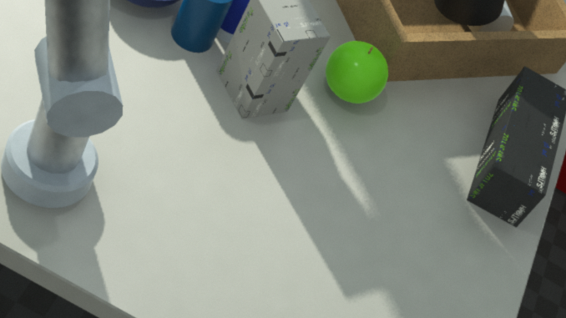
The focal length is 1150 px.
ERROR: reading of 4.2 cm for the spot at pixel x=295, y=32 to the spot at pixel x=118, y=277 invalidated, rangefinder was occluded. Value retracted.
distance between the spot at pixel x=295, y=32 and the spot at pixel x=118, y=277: 31.8 cm.
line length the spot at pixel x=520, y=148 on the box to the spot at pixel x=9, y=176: 58.2 cm.
